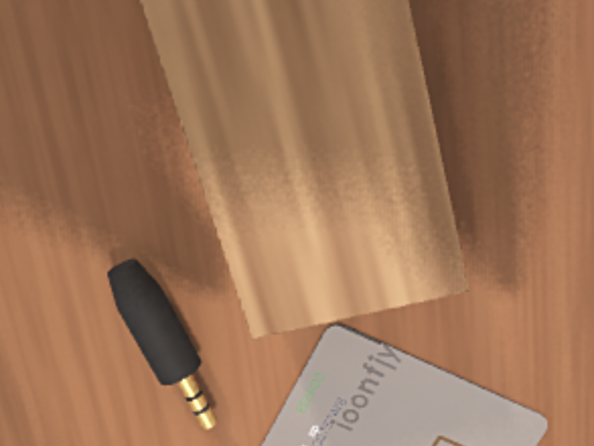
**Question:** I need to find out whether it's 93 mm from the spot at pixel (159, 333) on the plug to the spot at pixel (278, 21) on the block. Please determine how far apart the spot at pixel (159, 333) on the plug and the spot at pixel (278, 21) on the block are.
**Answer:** 66 mm

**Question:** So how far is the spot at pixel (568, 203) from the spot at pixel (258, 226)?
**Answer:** 62 mm

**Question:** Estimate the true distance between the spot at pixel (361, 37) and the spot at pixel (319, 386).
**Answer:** 77 mm

